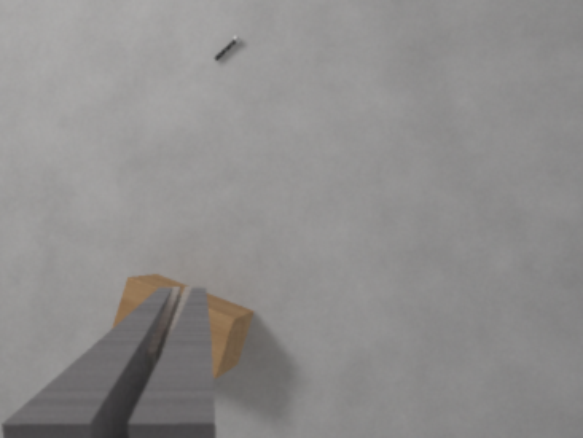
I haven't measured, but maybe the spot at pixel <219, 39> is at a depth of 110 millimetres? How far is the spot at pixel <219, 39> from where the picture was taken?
around 445 millimetres

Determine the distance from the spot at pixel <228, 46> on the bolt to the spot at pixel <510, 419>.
around 362 millimetres

